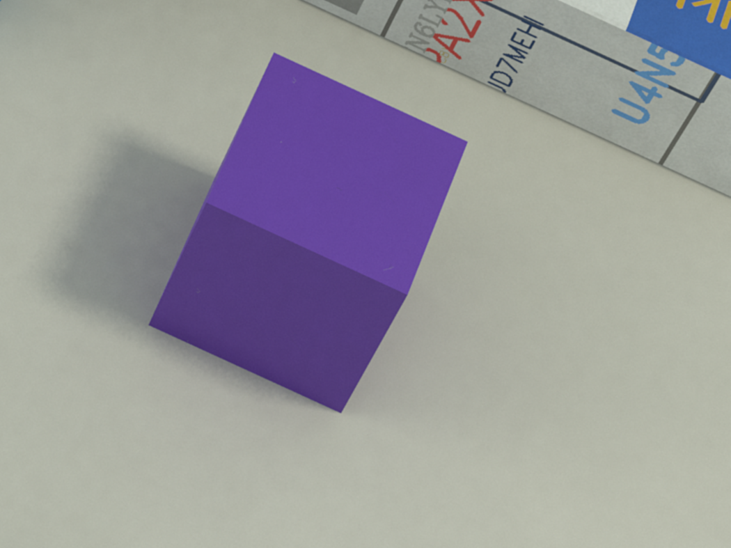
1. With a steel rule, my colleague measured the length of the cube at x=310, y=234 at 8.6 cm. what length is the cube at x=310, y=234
8.6 cm
